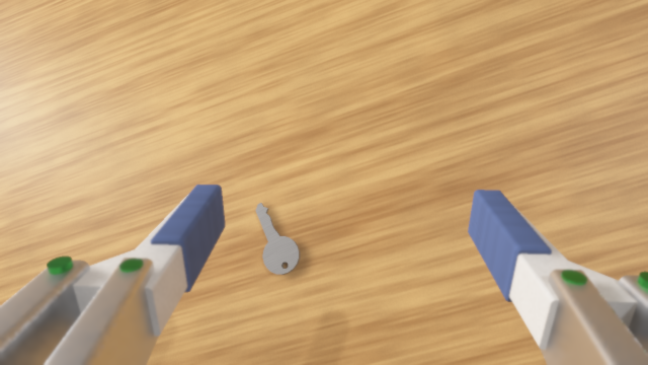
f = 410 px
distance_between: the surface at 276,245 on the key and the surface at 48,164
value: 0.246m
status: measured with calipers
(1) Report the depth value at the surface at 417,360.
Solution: around 0.275m
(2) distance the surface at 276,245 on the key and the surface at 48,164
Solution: 0.246m
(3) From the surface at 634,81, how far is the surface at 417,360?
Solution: around 0.246m
